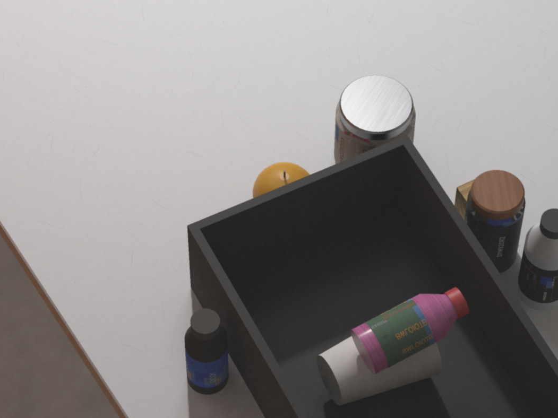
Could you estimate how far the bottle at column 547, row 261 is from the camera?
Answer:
approximately 7.2 feet
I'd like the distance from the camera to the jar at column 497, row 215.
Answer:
approximately 7.2 feet
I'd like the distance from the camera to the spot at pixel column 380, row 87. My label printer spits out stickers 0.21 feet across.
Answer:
approximately 7.6 feet
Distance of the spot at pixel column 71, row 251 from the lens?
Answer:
approximately 7.6 feet
